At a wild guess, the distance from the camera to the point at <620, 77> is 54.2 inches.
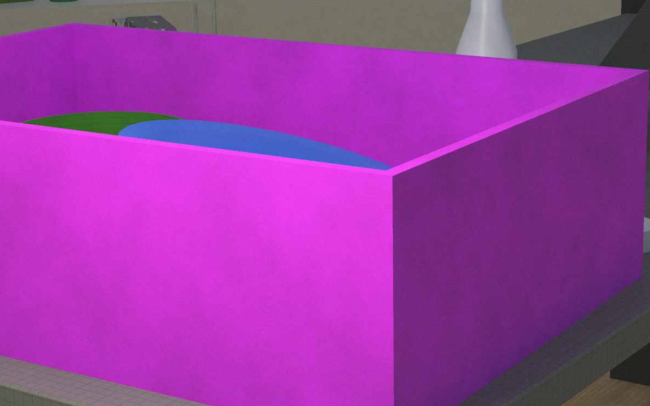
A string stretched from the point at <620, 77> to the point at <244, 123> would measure 15.3 inches.
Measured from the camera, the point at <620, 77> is 46.9 inches away.
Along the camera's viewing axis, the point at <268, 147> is 48.9 inches out.
